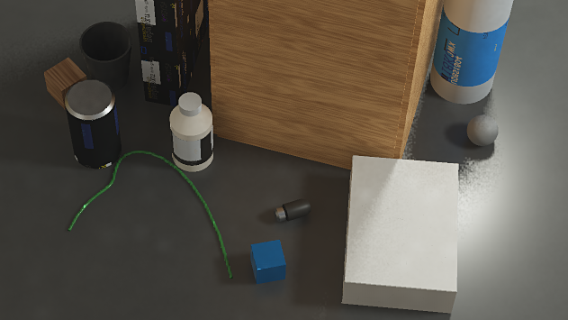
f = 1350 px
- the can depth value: 1.75 m.
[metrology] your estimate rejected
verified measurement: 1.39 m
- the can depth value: 1.39 m.
